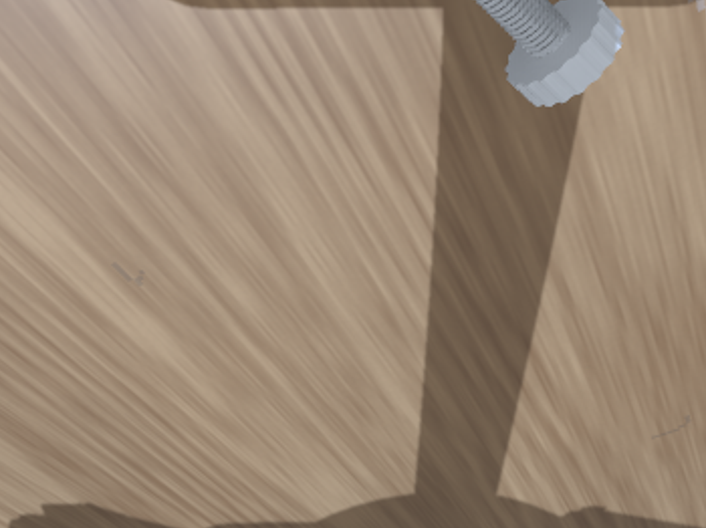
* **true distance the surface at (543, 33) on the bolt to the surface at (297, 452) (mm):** 74
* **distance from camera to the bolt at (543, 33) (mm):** 64
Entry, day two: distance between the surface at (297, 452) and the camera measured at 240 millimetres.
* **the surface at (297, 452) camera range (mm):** 240
